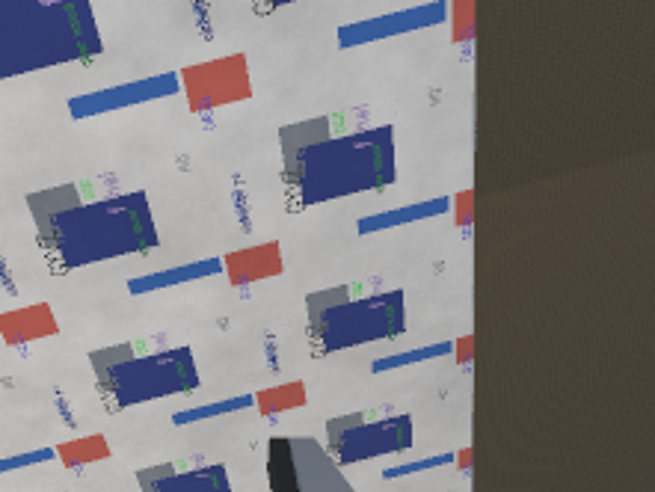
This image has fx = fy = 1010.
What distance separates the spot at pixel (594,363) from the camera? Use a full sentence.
The distance between the lens and the spot at pixel (594,363) is 214.5 cm.
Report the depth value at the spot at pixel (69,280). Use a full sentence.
Seen from the camera, the spot at pixel (69,280) lies at a depth of 62.8 cm.
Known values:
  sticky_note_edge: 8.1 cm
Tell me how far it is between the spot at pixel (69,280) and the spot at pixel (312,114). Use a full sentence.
A straight line from the spot at pixel (69,280) to the spot at pixel (312,114) would be 18.6 cm long.
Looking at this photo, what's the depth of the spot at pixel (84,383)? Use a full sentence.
Relative to the camera, the spot at pixel (84,383) sits at a depth of 70.4 cm.
